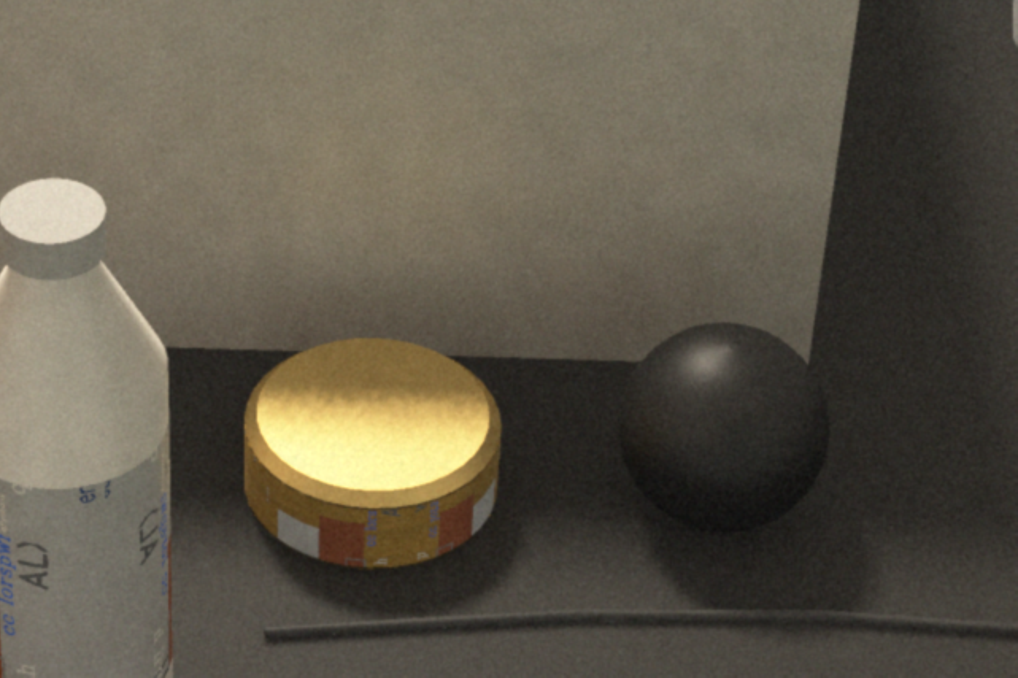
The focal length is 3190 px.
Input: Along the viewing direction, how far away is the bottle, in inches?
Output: 35.5
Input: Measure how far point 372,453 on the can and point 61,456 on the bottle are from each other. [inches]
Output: 6.5
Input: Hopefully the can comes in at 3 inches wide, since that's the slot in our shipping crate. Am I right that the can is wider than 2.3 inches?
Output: yes
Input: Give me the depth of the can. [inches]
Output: 40.8
